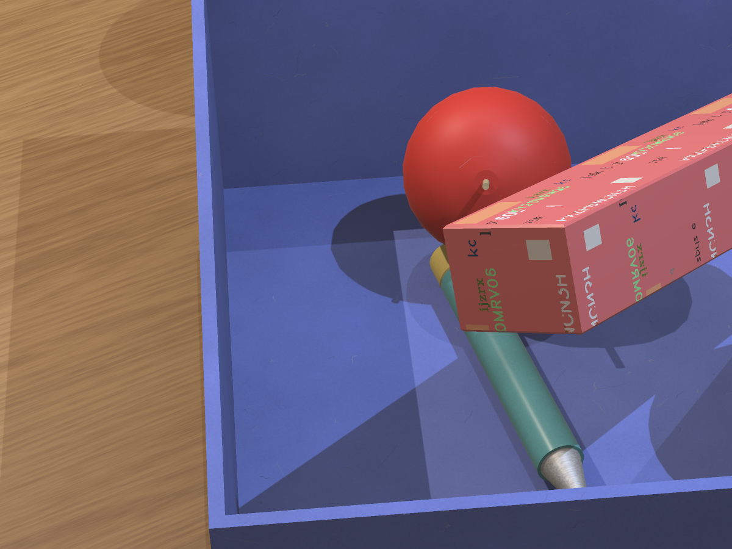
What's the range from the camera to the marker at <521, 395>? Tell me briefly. Its depth is about 766 mm.
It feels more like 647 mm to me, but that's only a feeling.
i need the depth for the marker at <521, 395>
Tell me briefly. It's about 766 mm away.
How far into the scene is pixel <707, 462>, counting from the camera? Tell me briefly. Approximately 761 mm.
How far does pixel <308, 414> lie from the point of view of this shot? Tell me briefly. Estimated at 785 mm.
